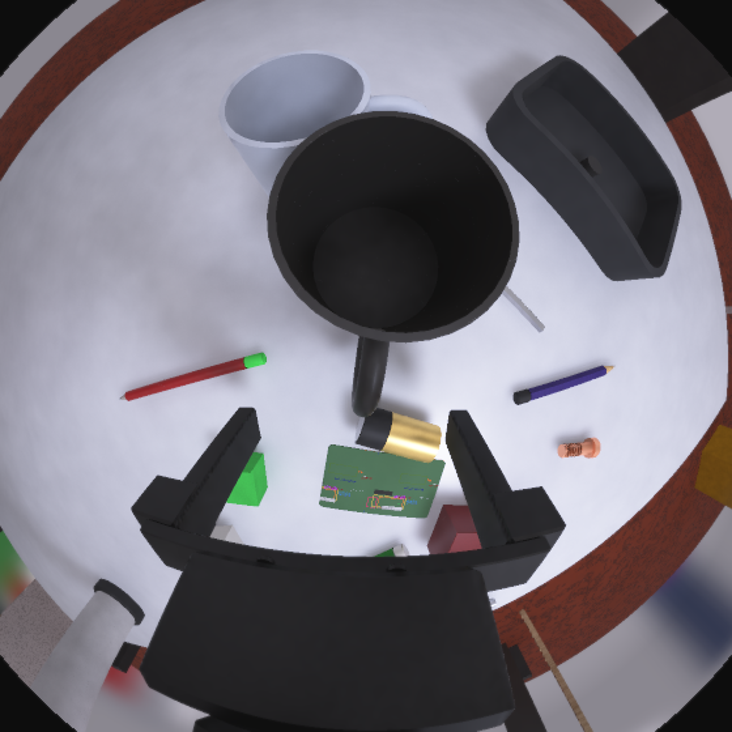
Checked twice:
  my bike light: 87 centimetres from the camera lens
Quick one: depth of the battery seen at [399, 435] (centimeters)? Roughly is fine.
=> 17 centimetres
